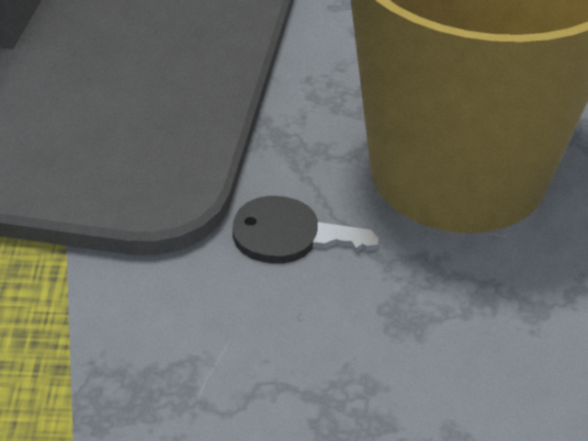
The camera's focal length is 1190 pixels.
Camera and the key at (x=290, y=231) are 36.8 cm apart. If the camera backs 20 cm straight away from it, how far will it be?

That would be 56.8 cm.

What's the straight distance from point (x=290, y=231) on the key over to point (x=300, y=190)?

2.3 cm

